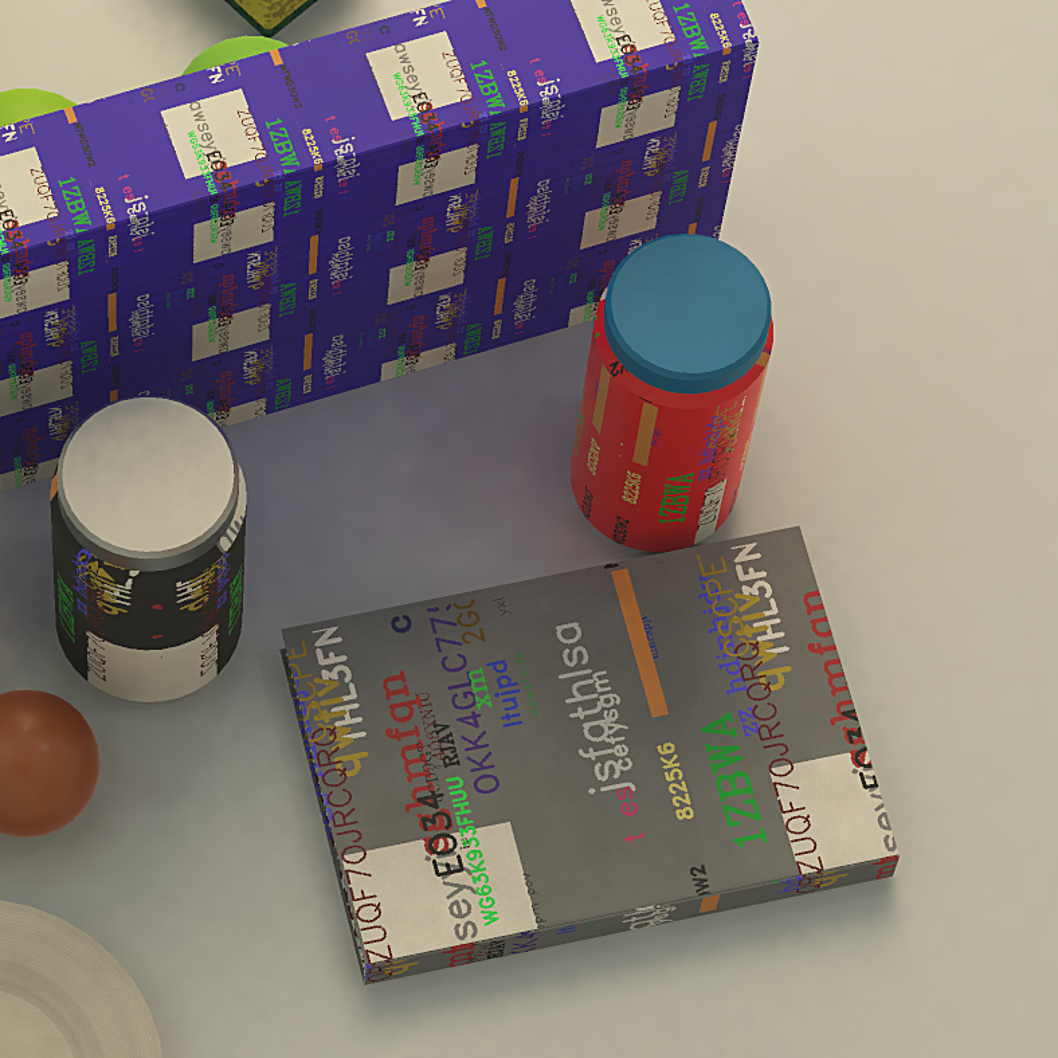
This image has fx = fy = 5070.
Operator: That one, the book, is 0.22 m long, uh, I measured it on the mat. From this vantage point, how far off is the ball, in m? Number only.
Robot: 2
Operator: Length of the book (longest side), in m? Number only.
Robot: 0.22
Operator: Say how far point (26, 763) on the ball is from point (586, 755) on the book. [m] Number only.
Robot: 0.23
